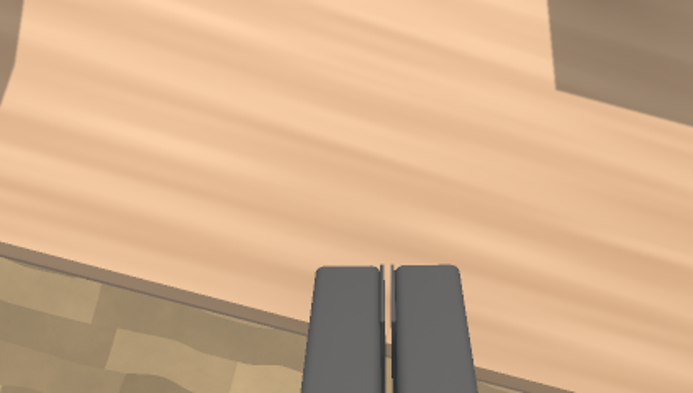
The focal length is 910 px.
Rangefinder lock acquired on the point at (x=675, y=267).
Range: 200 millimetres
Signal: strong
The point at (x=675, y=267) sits 200 millimetres from the camera.
